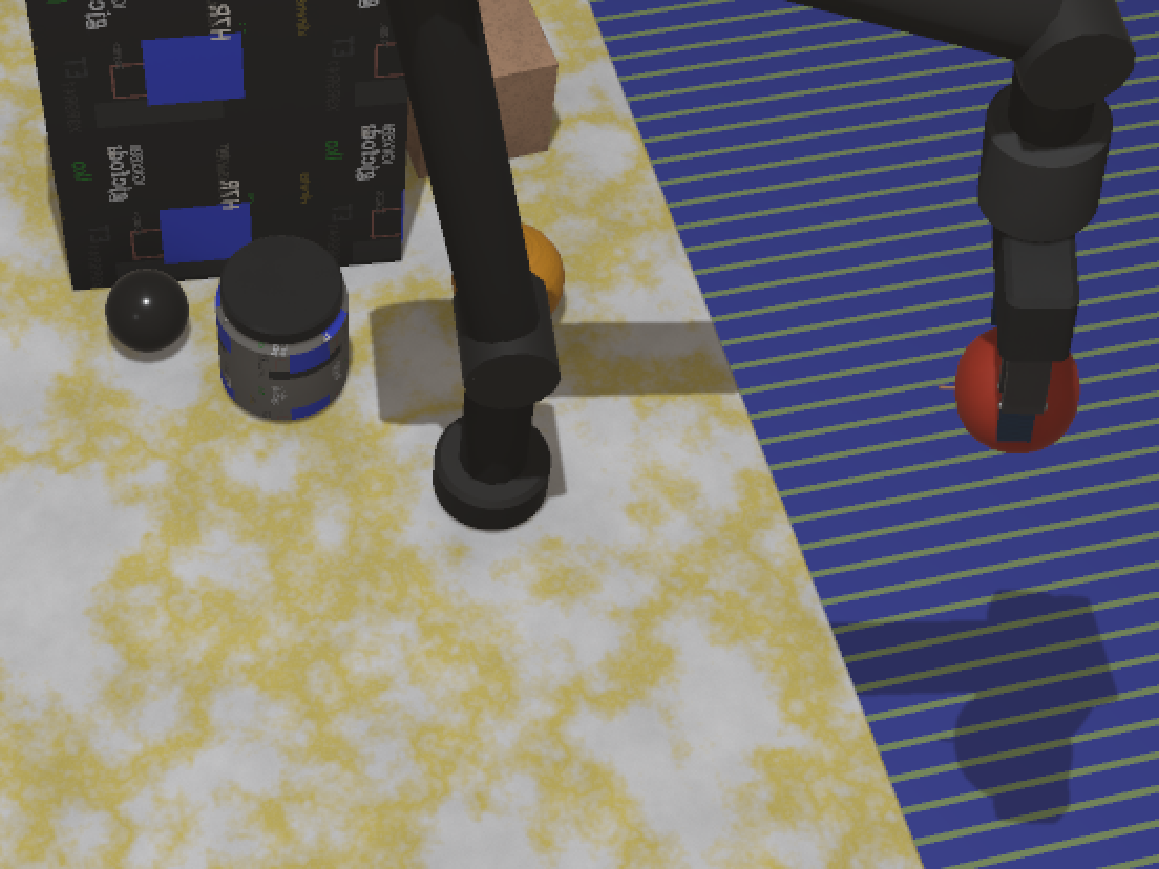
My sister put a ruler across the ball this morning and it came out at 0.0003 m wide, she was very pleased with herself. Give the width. Roughly 0.05 m. The 0.0003 m figure must have the wrong number or unit.
